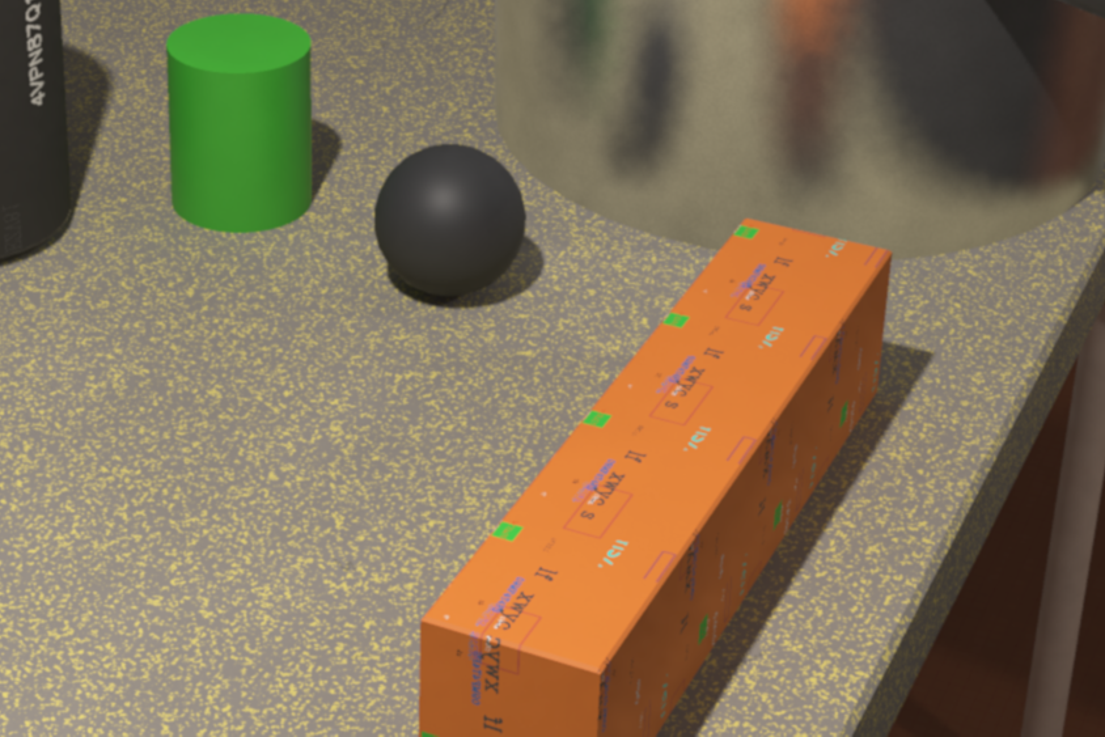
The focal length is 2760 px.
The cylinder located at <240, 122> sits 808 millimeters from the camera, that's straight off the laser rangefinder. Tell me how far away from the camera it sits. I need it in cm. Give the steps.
Depth = 80.8 cm (from the question)
So the depth is 80.8 cm.
